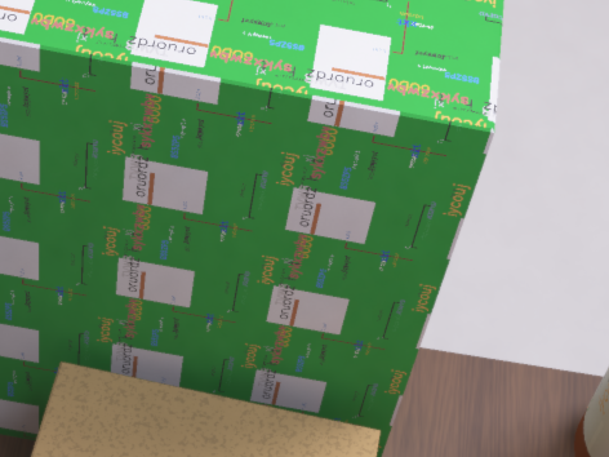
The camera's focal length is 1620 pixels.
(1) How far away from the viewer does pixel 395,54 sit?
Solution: About 482 millimeters.
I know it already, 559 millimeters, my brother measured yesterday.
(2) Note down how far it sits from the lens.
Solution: 559 millimeters.
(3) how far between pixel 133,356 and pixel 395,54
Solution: About 195 millimeters.
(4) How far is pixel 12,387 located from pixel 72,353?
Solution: About 45 millimeters.
